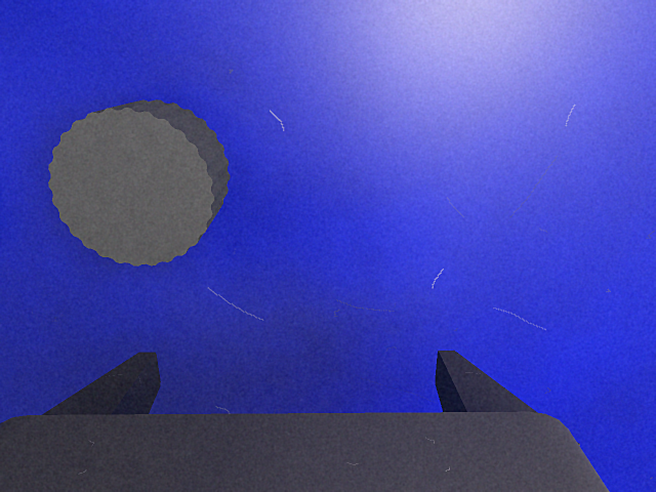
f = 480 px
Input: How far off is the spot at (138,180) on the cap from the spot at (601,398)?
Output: About 22.9 cm
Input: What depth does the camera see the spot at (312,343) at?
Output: About 22 cm
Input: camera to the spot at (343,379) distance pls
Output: About 22.7 cm
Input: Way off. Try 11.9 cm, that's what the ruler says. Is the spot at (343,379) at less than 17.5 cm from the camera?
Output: Yes
